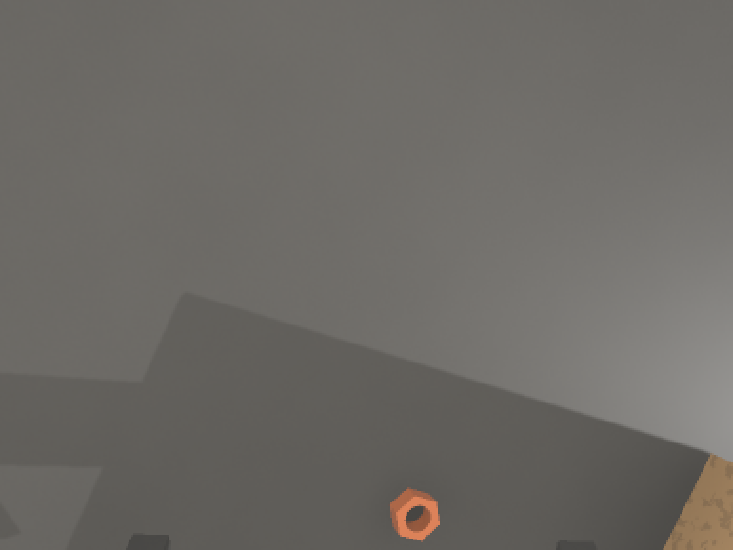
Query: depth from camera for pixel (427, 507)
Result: 15.9 centimetres.
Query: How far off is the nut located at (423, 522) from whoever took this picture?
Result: 16.2 centimetres, roughly.
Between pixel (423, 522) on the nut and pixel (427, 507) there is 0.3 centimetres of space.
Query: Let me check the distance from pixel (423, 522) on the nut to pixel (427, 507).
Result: Based on your figure, 0.3 centimetres.
